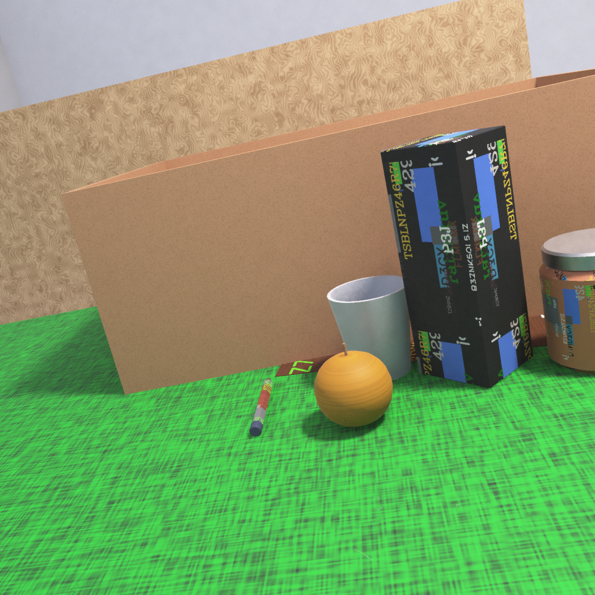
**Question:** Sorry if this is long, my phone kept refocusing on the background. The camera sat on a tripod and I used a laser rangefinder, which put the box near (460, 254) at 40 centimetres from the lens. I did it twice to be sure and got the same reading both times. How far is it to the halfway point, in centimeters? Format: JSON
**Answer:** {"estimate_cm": 20}

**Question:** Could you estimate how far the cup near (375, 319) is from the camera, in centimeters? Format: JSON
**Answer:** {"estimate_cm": 44.3}

